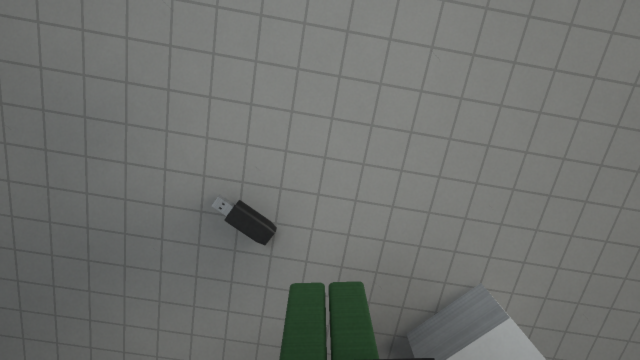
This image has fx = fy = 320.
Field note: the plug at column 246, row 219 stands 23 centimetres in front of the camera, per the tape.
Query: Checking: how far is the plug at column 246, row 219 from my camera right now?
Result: 23 centimetres
